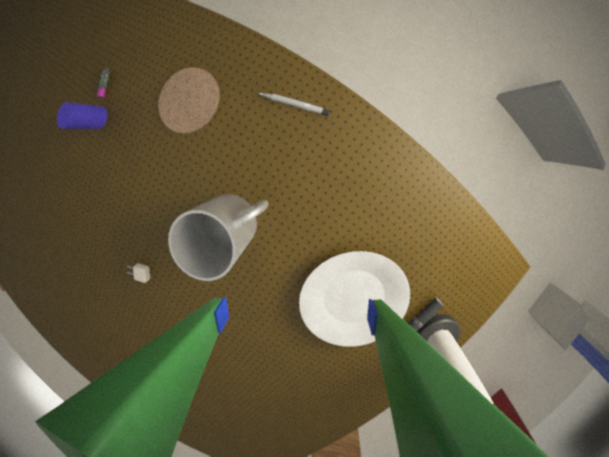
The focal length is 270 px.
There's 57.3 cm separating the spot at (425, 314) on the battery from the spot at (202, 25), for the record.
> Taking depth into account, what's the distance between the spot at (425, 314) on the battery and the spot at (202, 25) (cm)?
57.3
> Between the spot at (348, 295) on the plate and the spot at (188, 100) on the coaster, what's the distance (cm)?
37.7
